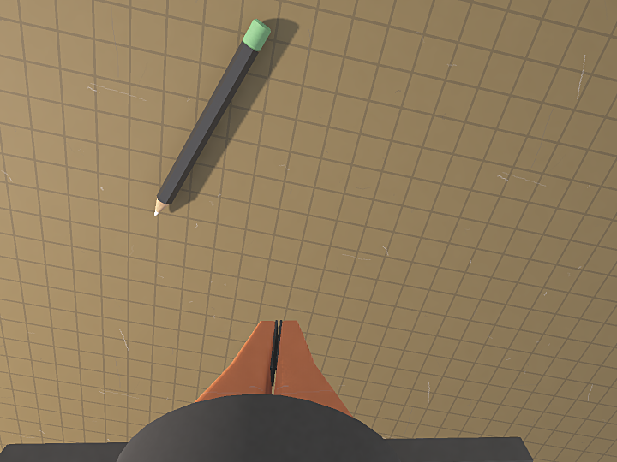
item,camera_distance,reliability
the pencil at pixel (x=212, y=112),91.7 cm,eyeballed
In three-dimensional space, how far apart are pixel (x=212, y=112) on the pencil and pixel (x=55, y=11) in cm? 8.2 cm
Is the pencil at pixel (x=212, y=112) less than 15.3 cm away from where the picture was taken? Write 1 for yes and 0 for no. 0
